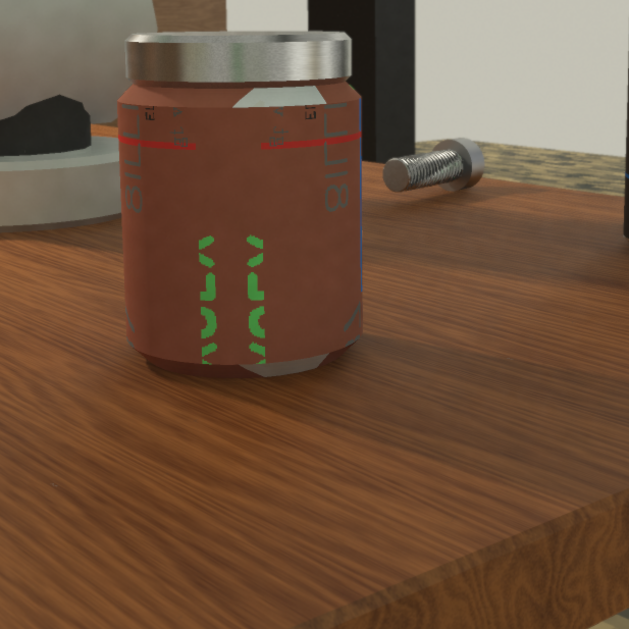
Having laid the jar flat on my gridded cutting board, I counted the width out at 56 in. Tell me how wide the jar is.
It looks closer to 2.8 in, so I'd double-check that 56 in.
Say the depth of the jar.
13.9 in.
